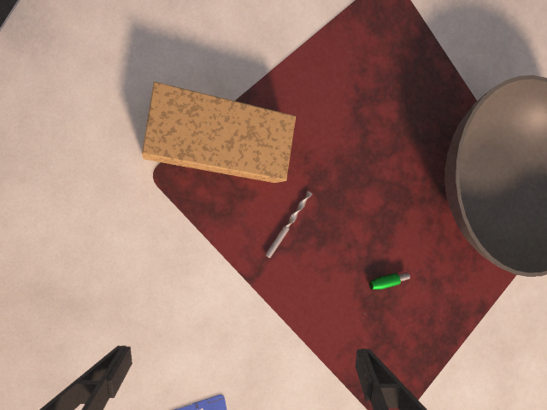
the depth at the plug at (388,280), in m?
around 0.278 m

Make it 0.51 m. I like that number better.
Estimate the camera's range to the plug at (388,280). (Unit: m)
around 0.278 m

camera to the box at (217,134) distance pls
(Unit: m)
around 0.221 m

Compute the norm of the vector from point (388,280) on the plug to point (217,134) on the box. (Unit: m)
around 0.167 m

